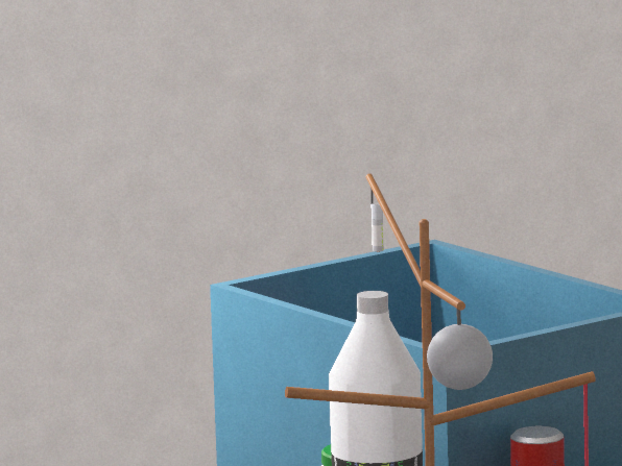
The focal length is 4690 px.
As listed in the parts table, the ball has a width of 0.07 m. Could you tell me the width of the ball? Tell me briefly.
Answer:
In reality, the ball is 0.07 m wide.
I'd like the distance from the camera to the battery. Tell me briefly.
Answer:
The camera sees the battery at a depth of 5.4 m.
